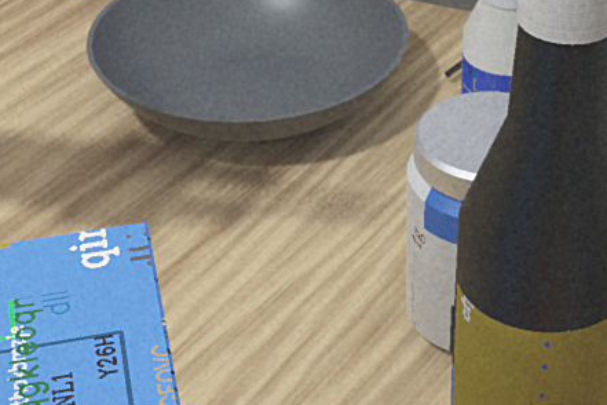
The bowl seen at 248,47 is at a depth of 79 cm.
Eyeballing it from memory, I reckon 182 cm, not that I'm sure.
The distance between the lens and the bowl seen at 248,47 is 79 cm.
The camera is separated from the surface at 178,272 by 64 cm.
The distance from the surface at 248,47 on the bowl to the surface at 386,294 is 23 cm.
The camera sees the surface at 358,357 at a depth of 58 cm.
